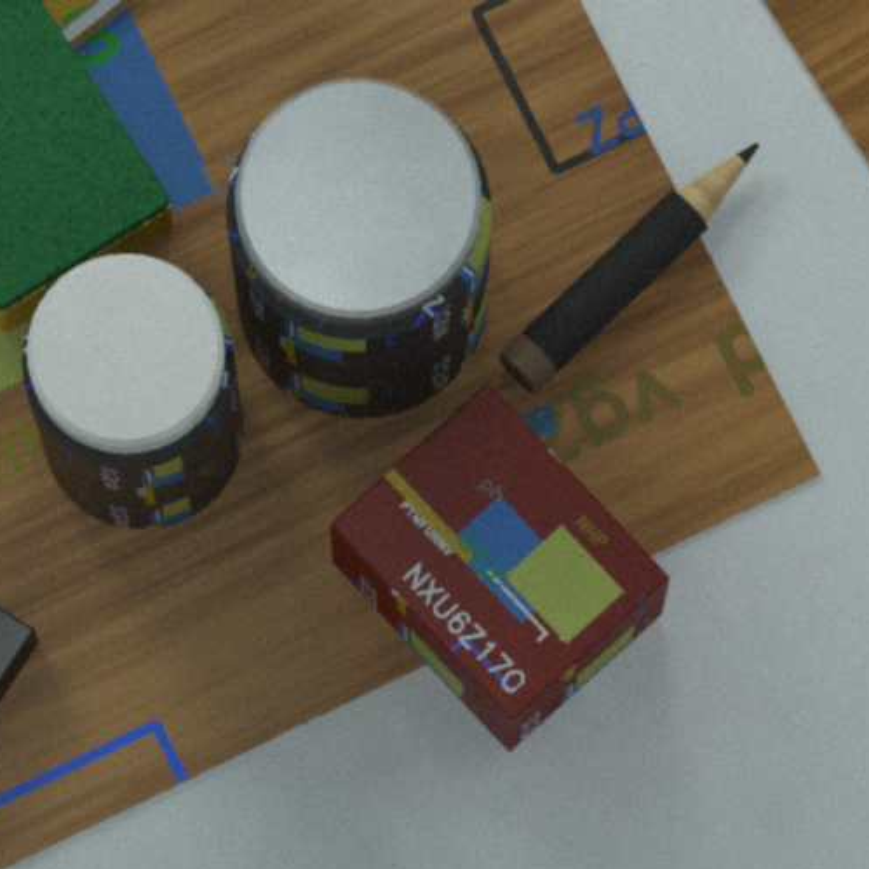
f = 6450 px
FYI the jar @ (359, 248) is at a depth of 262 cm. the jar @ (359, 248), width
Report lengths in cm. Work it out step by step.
Distance from the camera = 262.0 cm (your figure)
Endpoints: (230, 248), (488, 248)
Span in the image = 488 − 230 = 258 px
Actual span = distance from the camera × span in the image / focal length = 262.0 × 258 / 6450 = 10.5 cm
